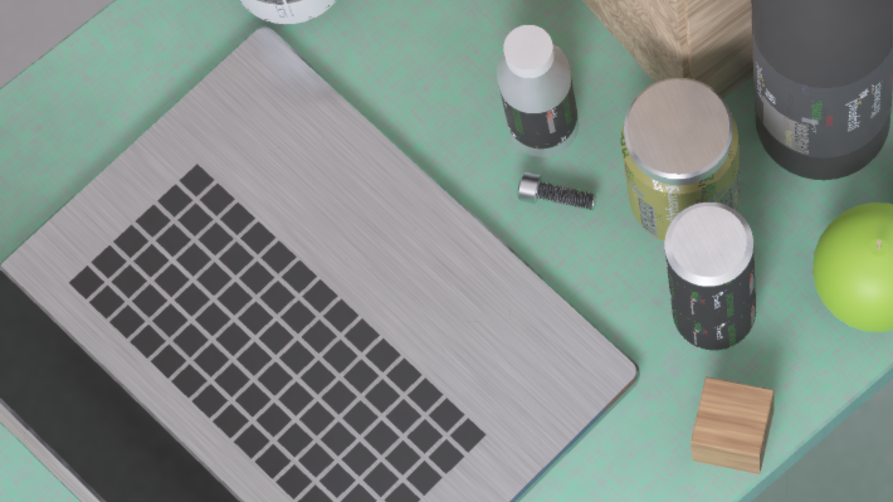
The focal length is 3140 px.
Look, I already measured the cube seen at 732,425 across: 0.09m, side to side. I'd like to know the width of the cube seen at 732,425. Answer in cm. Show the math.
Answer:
Physical size ≈ 9.0 cm, as given
There's nothing to calculate: the width is 9.0 cm.
